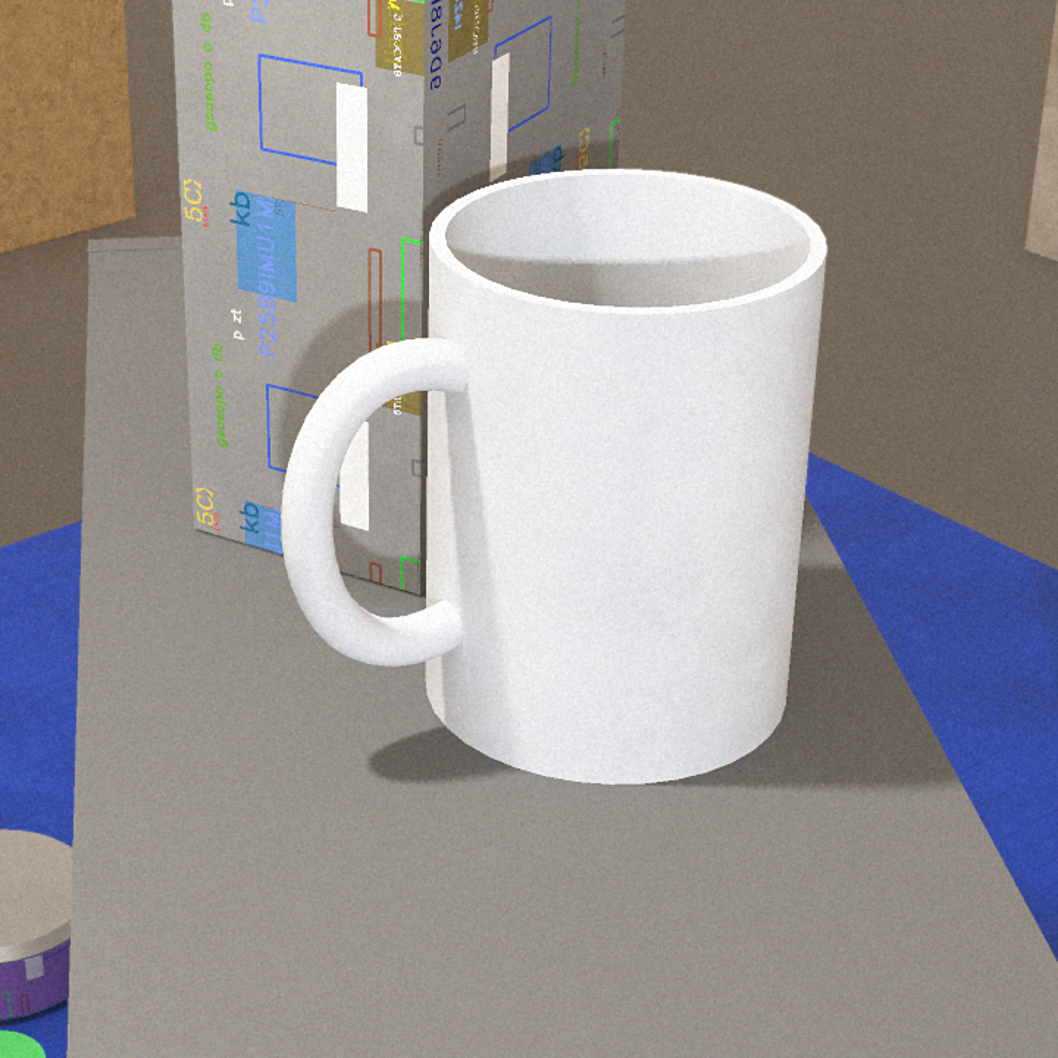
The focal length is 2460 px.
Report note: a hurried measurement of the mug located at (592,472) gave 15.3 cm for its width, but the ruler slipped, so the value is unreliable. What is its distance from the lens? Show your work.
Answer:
True size ≈ 10.2 cm
Edges: (294, 447), (805, 493)
Apparent size = √((805 − 294)² + (493 − 447)²) = 513 px
Depth = focal length × true size ÷ apparent size = 2460 × 10.2 ÷ 513 = 48.9 cm
